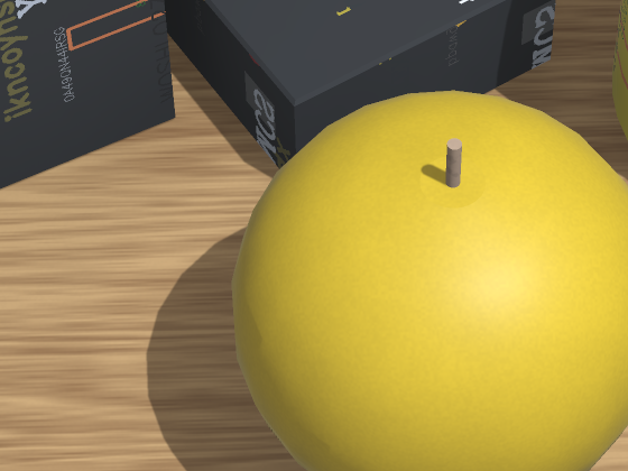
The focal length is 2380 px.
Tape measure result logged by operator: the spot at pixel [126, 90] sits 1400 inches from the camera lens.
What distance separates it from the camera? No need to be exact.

That 1400 inches doesn't fit this picture. I'd estimate 19 inches.

